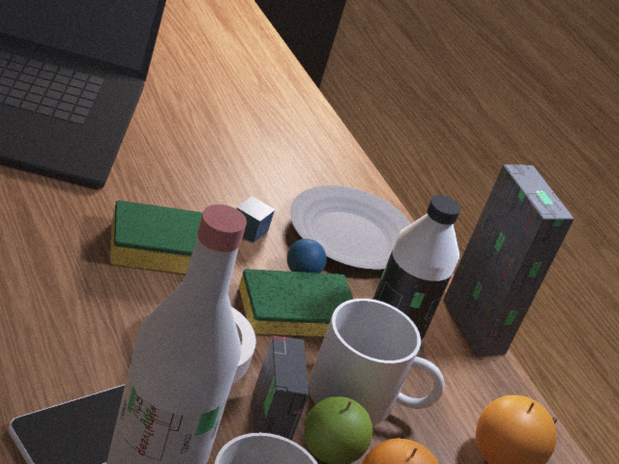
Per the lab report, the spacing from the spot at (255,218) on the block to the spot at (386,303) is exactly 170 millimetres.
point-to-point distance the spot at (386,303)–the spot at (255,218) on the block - 170 millimetres
